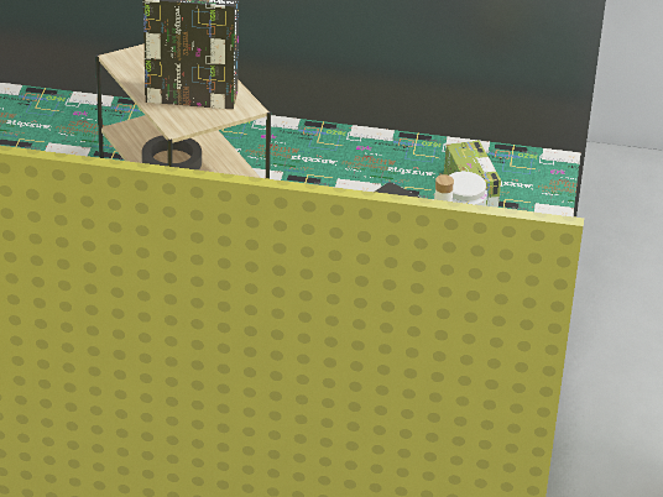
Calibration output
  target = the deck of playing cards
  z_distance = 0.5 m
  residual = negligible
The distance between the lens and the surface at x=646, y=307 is 5 m.
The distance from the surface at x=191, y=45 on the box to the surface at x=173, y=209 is 0.5 m.
